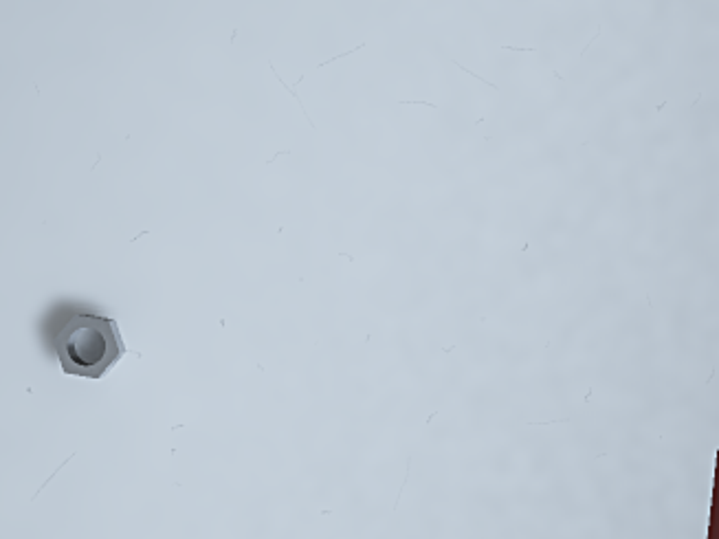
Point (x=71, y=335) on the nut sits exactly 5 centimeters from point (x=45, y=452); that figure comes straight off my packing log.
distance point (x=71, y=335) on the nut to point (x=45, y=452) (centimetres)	5
